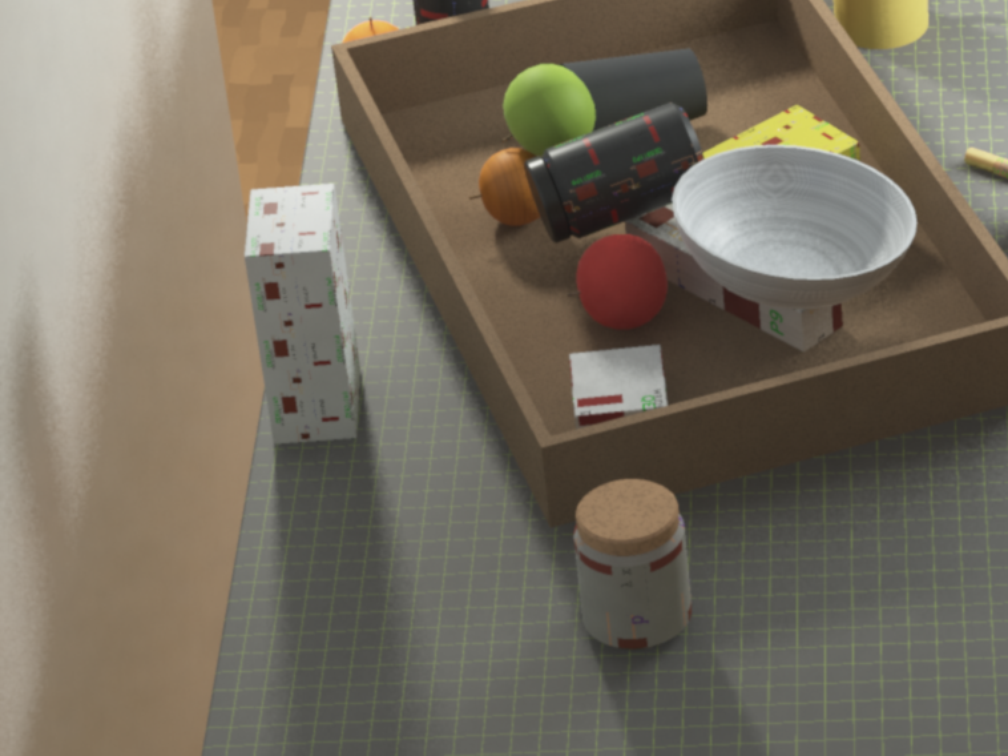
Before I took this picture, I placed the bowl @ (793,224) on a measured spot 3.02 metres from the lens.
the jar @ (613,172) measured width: 0.06 metres
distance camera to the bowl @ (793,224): 3.02 metres
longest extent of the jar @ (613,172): 0.12 metres
